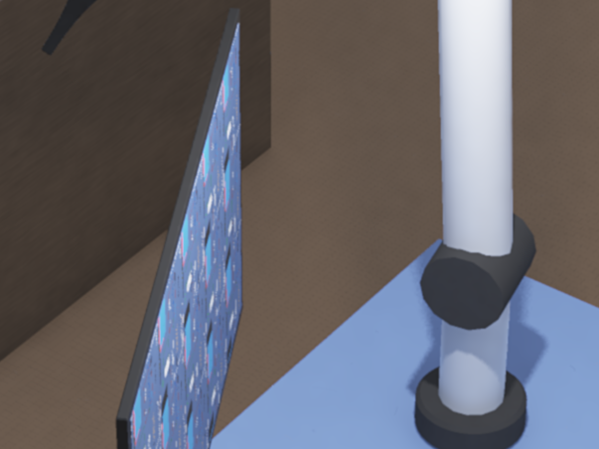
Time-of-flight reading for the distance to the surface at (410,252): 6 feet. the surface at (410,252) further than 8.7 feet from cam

no

